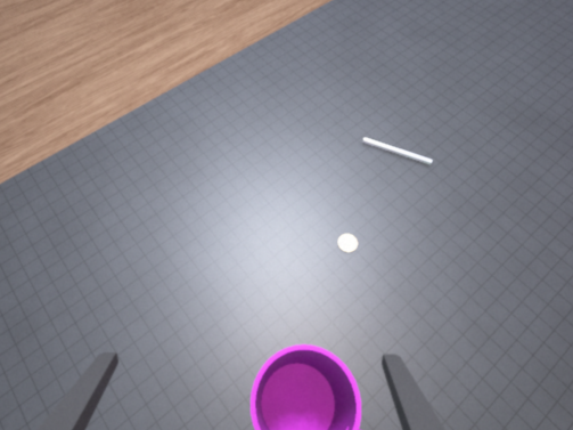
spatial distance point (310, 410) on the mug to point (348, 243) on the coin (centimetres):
16.1
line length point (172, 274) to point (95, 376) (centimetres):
25.9
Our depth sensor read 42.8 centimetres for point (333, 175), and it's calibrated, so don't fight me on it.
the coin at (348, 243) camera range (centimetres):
38.7
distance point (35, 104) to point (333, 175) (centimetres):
174.9
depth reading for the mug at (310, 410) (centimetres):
31.5
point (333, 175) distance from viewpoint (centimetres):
42.8
